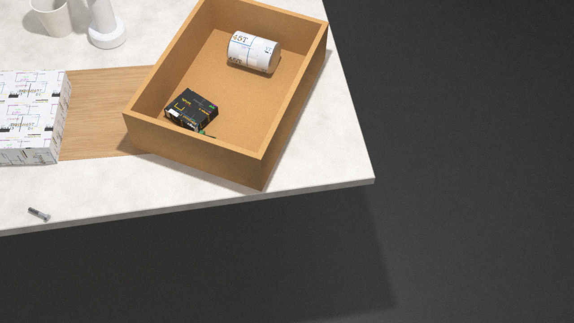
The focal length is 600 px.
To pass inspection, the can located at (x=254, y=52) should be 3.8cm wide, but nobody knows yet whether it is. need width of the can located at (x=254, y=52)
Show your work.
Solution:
Distance from the camera ~ 137.2 cm
Opposite edges: (248, 67), (258, 37)
Apparent size = sqrt((258 - 248)**2 + (67 - 37)**2) = 32 px
True size = distance from the camera * apparent size / focal length = 137.2 * 32 / 600 = 7.3 cm
